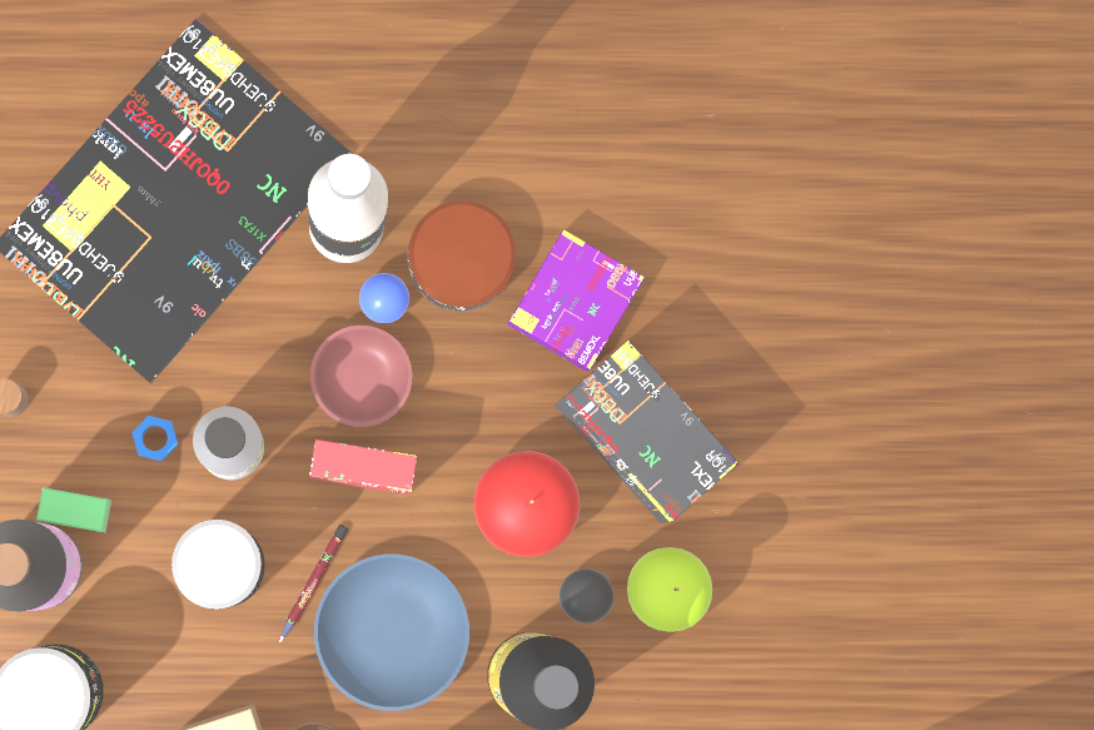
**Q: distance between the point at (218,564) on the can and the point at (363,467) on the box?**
About 14 centimetres

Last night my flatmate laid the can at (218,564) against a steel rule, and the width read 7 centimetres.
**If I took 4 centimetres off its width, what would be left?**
3 centimetres

